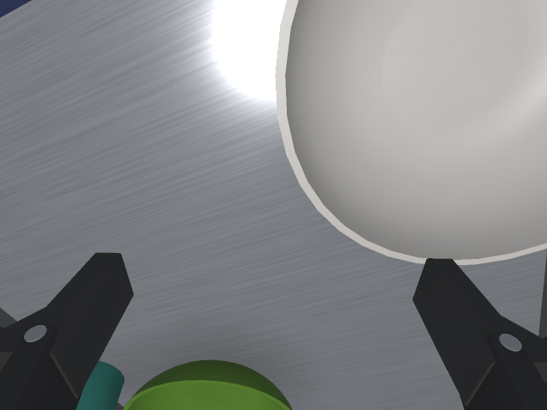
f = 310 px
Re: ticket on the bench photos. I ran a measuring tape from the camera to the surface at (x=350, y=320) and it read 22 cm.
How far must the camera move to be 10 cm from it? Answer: 12 cm
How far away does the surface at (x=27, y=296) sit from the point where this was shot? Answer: 21.1 cm
